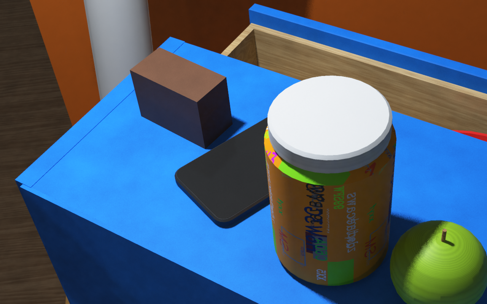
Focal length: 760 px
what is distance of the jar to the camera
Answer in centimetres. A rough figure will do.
approx. 44cm
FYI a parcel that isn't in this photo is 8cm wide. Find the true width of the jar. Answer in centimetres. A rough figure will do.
approx. 8cm
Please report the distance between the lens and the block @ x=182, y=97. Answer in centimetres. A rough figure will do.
approx. 60cm
